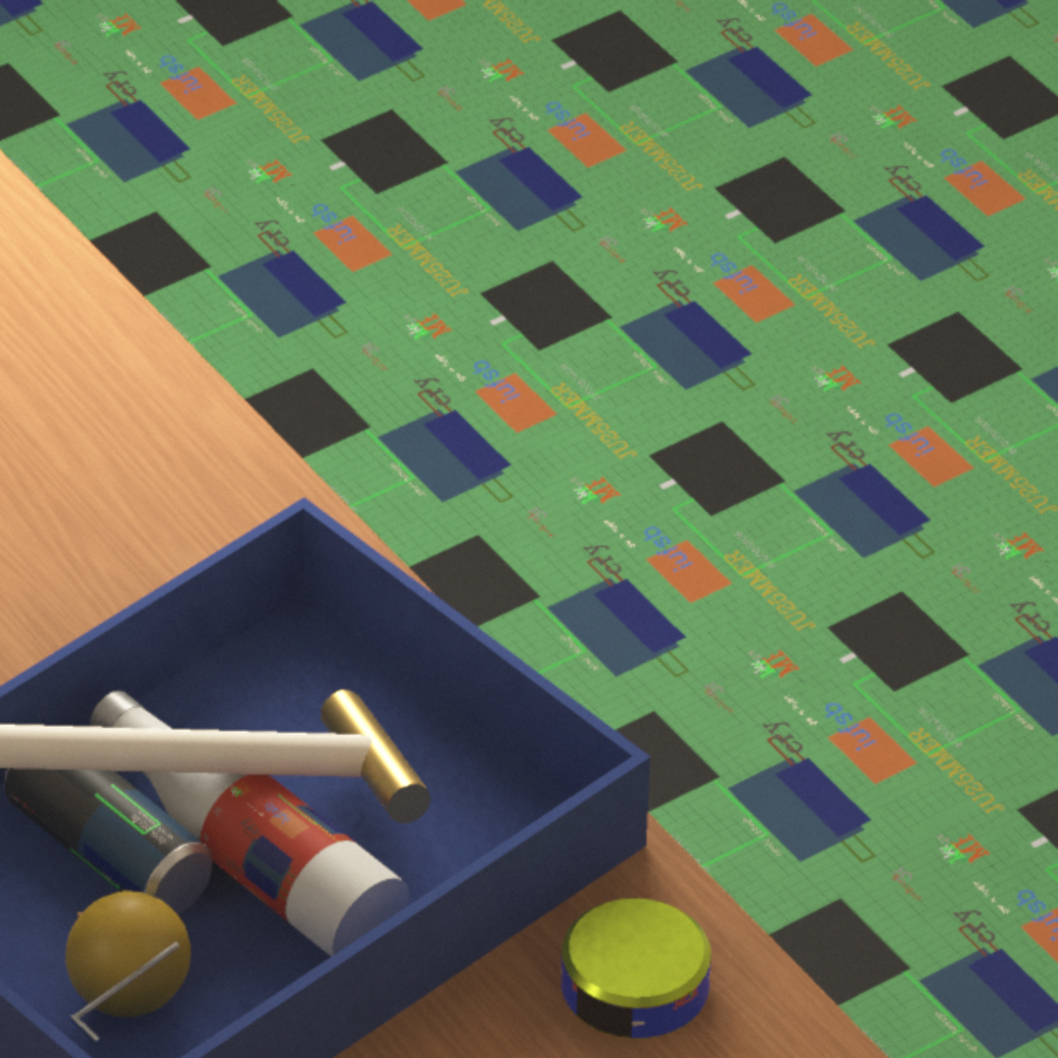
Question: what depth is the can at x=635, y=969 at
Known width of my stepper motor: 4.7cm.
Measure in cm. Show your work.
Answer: Actual size ≈ 8.4 cm
Edge pixels: (561, 969), (708, 969)
Size in pixels = 708 - 561 = 147 px
Focal length ≈ 6250 px
Distance from the camera = focal length * actual size / size in pixels = 6250 * 8.4 / 147 = 357.1 cm
